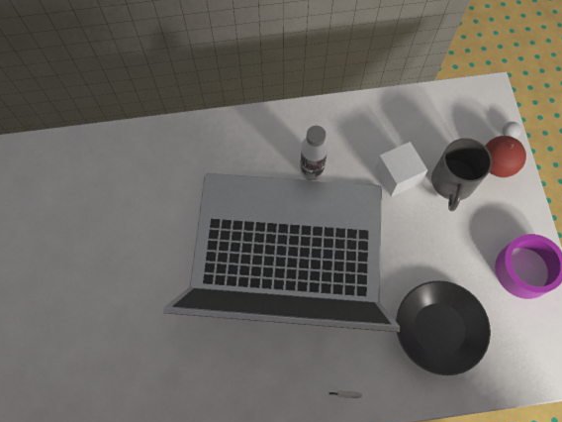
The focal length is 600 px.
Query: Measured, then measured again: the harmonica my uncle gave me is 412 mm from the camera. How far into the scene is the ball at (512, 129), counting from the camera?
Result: Approx. 1045 mm
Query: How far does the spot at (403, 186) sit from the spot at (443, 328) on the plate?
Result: Approx. 238 mm
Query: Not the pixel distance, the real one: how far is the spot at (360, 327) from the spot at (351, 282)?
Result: Approx. 198 mm
